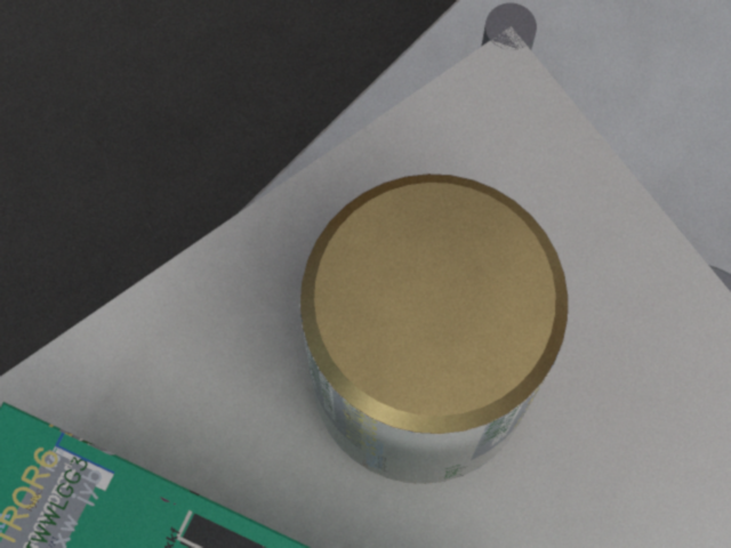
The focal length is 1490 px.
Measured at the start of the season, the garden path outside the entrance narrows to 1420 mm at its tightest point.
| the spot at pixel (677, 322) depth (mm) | 519 |
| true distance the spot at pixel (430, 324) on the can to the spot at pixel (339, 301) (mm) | 25 |
